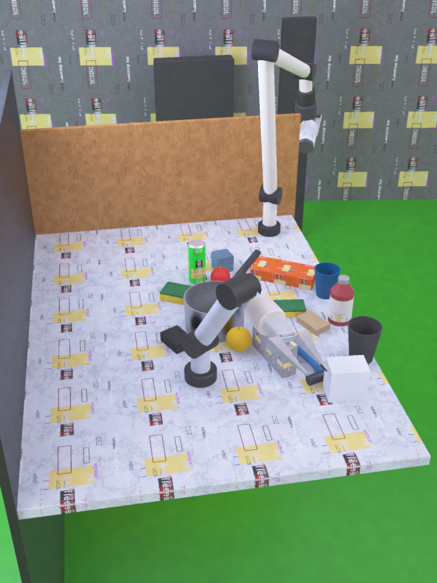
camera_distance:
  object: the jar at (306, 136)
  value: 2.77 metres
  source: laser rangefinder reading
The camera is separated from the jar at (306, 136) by 2.77 metres.
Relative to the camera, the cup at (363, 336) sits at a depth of 1.87 metres.
